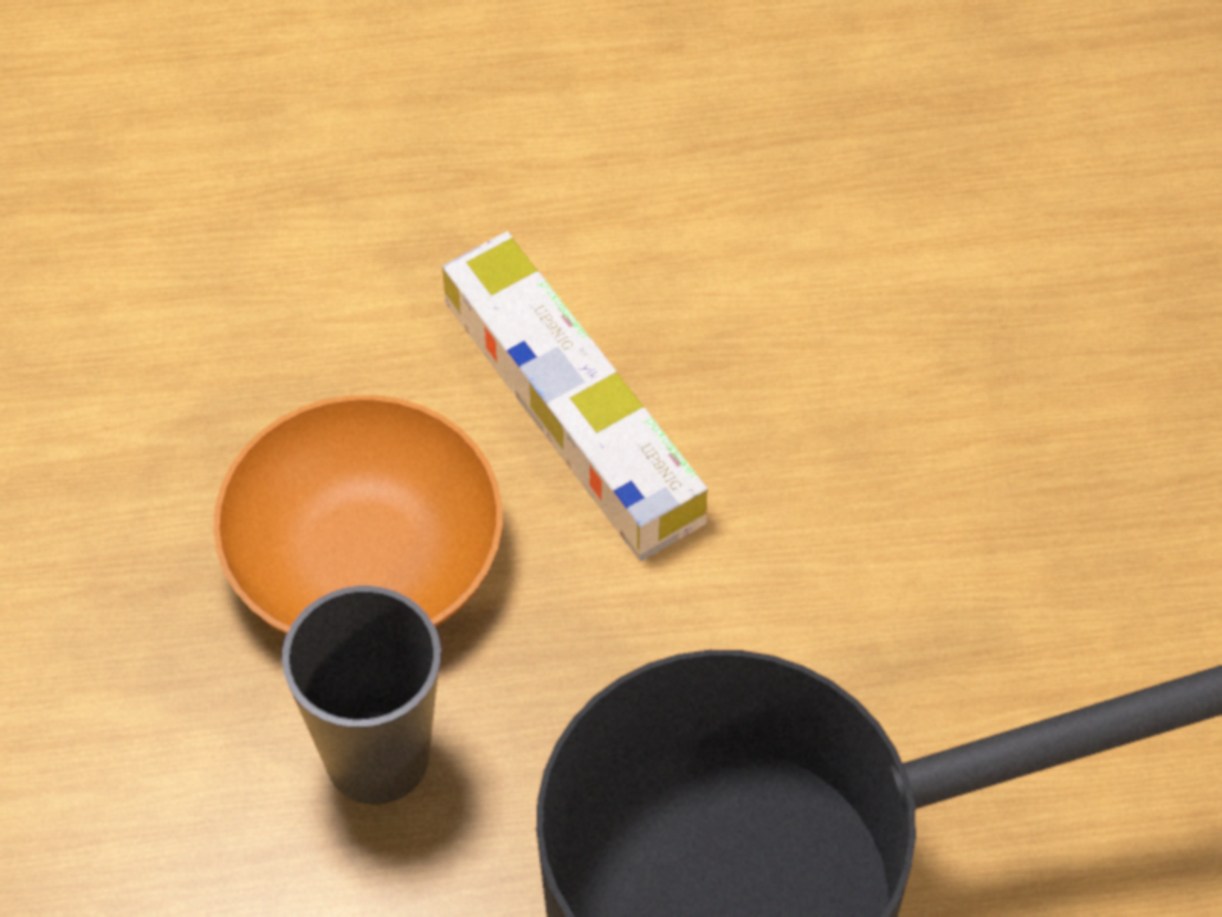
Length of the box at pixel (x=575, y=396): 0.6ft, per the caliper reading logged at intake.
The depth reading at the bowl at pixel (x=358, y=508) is 5ft.
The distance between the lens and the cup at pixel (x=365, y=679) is 4.7ft.
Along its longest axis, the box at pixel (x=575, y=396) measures 0.6ft.
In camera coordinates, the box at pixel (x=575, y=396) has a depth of 4.9ft.
